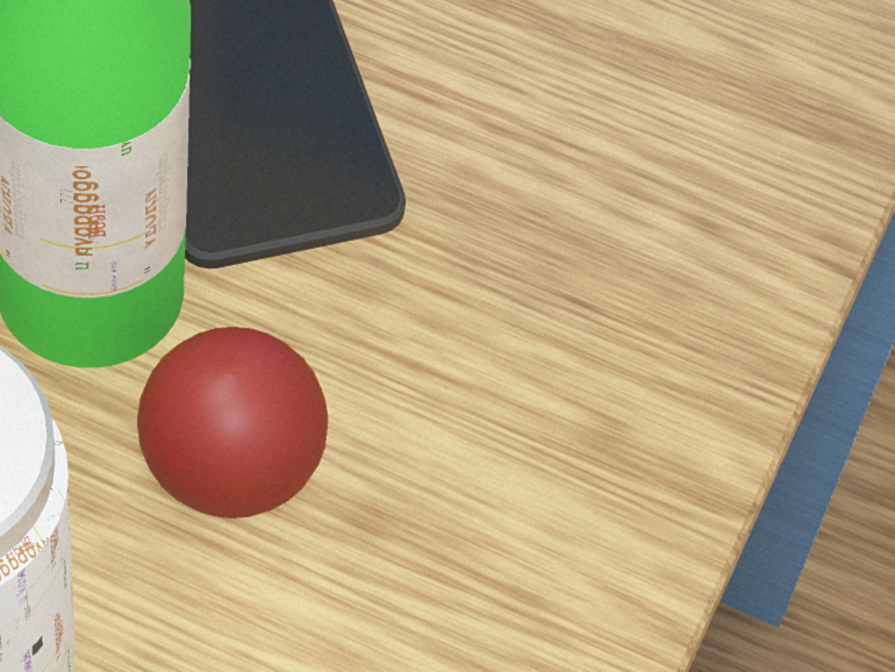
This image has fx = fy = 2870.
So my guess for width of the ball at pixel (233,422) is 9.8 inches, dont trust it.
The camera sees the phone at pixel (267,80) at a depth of 37.4 inches.
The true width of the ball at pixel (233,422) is 2.2 inches.
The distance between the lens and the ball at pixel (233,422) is 32.5 inches.
